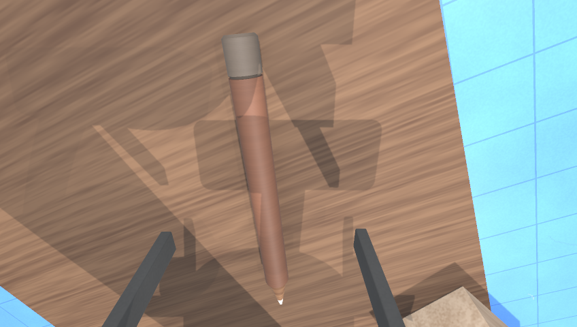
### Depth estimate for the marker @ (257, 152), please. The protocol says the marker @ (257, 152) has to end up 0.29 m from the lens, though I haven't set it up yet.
0.1 m.

